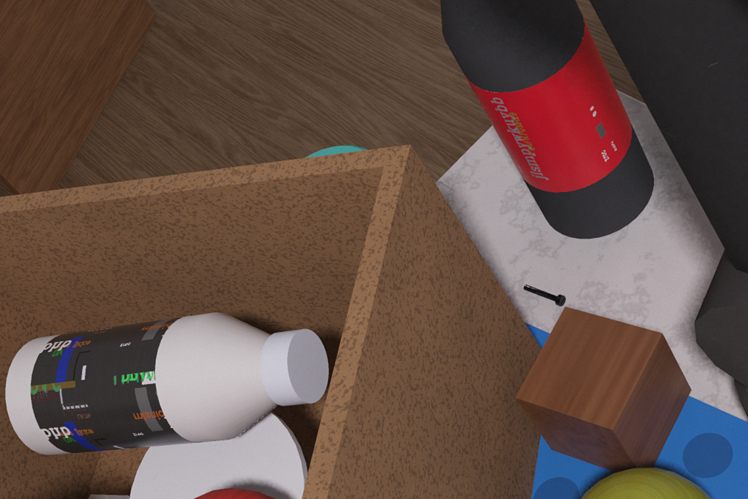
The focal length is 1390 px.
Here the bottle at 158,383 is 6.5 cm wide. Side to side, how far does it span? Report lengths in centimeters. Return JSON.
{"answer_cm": 6.5}

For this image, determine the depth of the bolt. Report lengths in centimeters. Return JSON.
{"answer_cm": 86}

